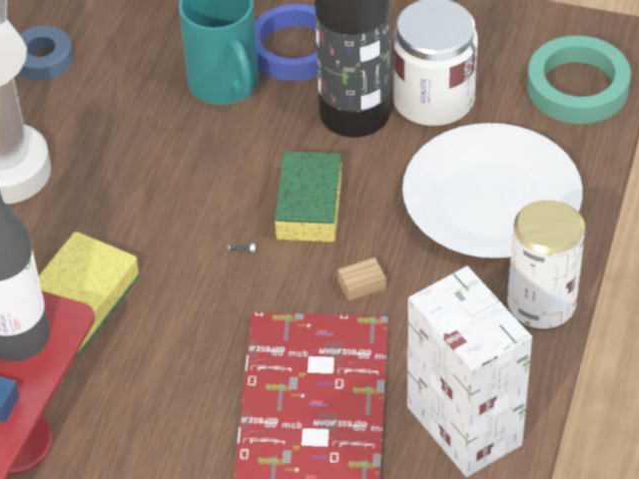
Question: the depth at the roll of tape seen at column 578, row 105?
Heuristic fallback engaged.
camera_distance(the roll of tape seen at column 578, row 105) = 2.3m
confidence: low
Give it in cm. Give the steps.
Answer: True size: about 10.6 cm
Opposite edges: (529, 72), (628, 86)
Apparent size = sqrt((628 - 529)^2 + (86 - 72)^2) = 100 px
Focal length: about 1930 px
Distance = focal length * true size / apparent size = 1930 * 10.6 / 100 = 204.6 cm
